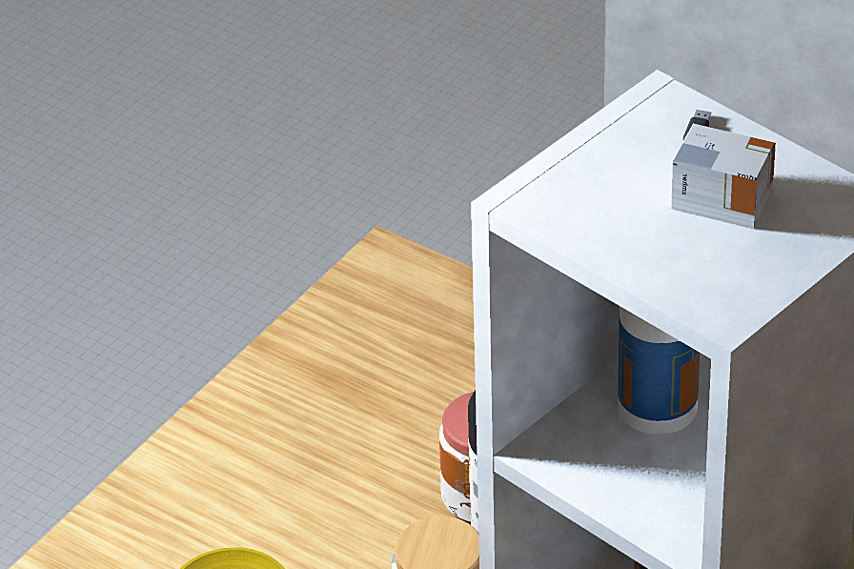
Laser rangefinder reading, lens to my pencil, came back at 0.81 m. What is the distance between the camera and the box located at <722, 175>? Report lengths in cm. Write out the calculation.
Real span ~ 7.7 cm
Edges: (673, 164), (772, 187)
Apparent span = sqrt((772 - 673)**2 + (187 - 164)**2) = 102 px
Focal length ~ 3070 px
Depth = focal length * real span / apparent span = 3070 * 7.7 / 102 = 231.8 cm
